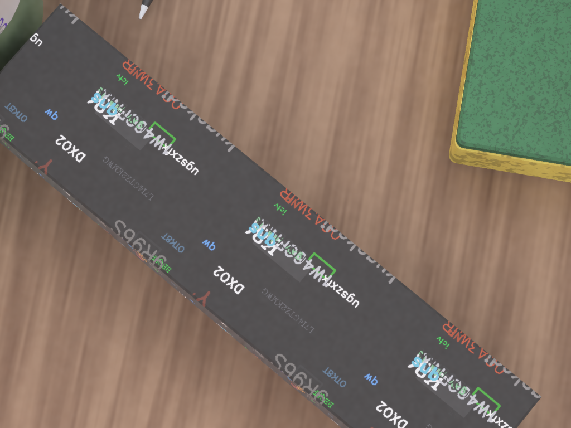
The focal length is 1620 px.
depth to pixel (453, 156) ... 55 centimeters.
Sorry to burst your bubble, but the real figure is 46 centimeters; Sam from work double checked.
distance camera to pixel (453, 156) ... 46 centimeters.
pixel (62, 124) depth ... 44 centimeters.
